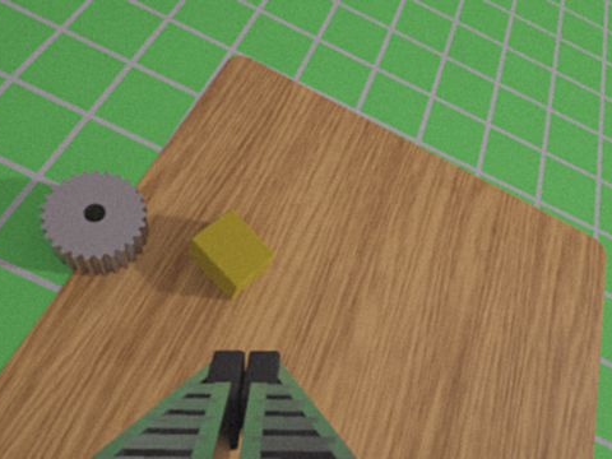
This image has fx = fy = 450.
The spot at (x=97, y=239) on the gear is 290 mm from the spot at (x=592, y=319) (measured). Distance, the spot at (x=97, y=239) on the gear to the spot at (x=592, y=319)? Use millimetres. 290
